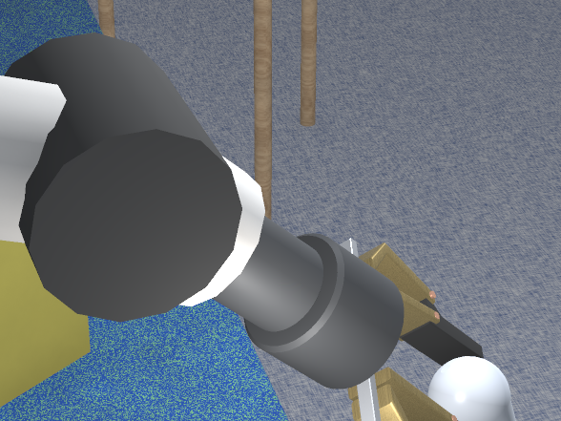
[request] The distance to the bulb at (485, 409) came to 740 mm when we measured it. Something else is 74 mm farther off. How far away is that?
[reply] That would be 814 mm.
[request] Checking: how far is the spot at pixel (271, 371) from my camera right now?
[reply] That's 1865 mm.
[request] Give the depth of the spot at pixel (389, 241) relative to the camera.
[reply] The camera is 2114 mm from the spot at pixel (389, 241).
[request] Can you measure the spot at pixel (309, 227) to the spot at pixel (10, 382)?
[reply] Straight line: 1184 mm.
